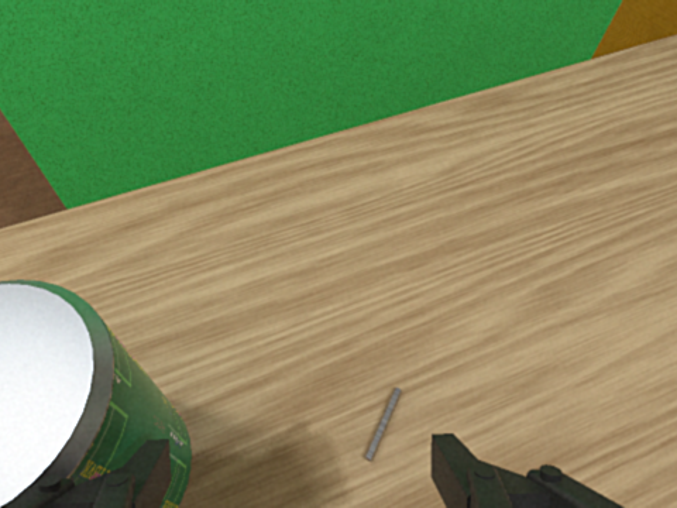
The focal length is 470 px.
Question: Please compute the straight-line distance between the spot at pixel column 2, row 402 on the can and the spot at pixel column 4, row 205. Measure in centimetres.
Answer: Approximately 135.8 centimetres.

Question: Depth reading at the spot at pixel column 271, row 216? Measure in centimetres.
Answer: About 29.3 centimetres from the camera.

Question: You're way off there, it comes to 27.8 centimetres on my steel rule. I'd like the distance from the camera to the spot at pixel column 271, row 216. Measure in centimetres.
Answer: That's 27.8 centimetres.

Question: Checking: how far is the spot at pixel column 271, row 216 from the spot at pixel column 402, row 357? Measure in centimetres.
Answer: 11.2 centimetres

